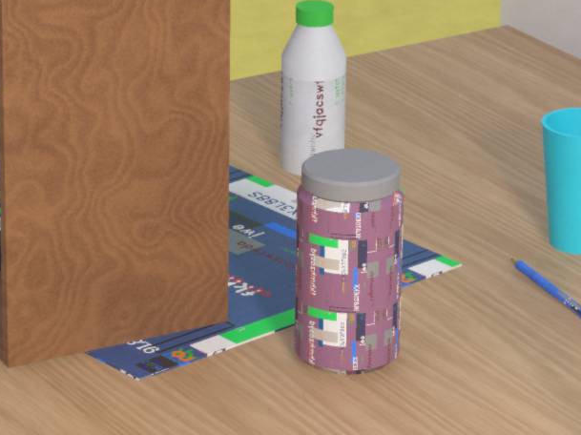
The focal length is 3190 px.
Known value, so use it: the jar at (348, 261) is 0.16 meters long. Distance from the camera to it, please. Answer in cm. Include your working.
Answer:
Actual size = 16.0 cm (your figure)
Edges: (347, 374), (350, 149)
Size in pixels = √((350 - 347)² + (374 - 149)²) = 225 px
Depth = focal length · actual size / size in pixels = 3190 · 16.0 / 225 = 226.8 cm
